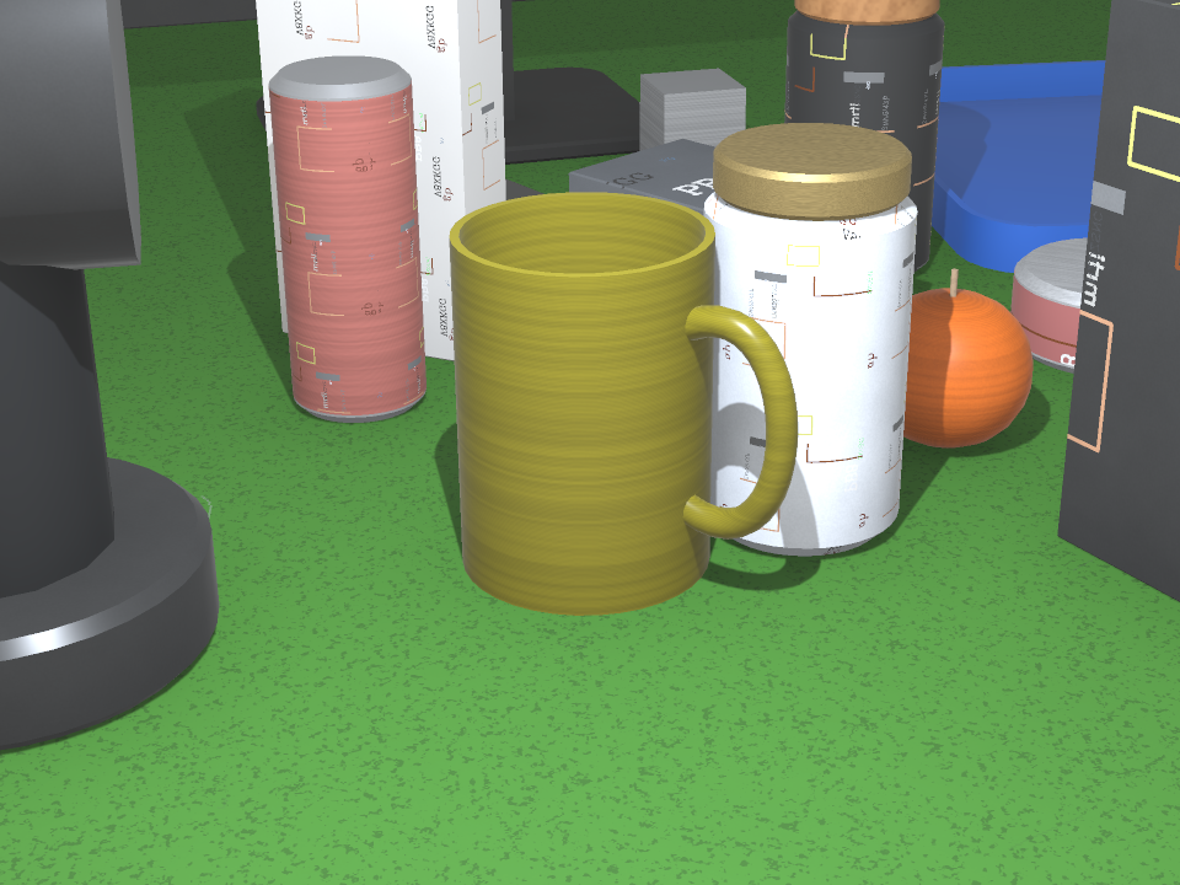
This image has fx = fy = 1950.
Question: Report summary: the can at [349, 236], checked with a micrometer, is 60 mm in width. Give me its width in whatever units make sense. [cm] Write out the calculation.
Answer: Actual span = 6.0 cm, as given
There's nothing to calculate: the width is 6.0 cm.
